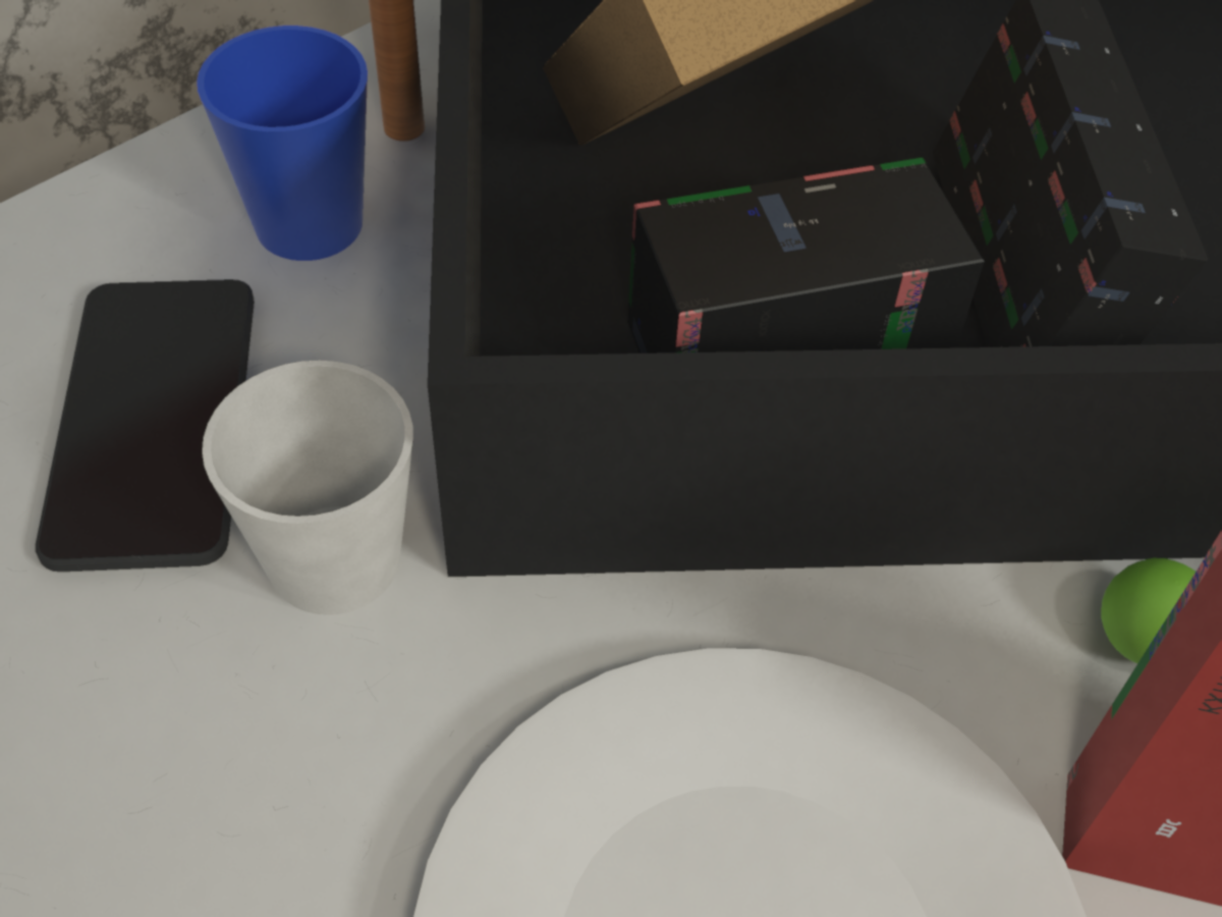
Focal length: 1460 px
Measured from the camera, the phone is 62.4 cm away.
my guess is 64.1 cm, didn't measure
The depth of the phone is 62.4 cm.
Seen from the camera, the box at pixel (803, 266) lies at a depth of 59.8 cm.
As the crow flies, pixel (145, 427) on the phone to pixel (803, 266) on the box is 28.8 cm.
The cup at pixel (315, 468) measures 7.1 cm across.
